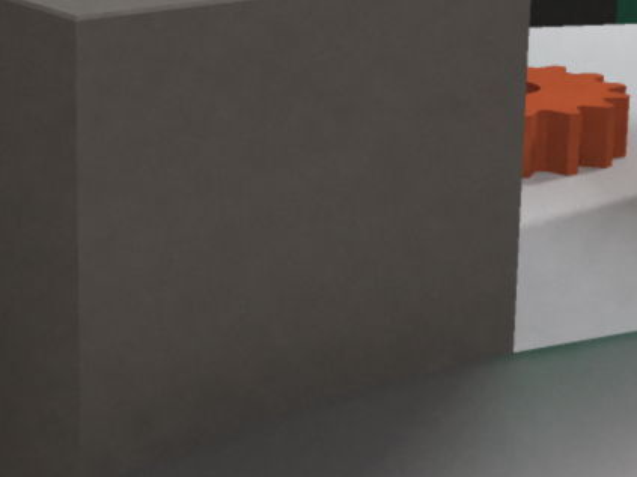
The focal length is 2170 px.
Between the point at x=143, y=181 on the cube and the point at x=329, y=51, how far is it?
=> About 25 millimetres
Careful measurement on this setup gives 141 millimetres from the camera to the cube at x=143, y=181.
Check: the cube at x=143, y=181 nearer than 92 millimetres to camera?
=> No
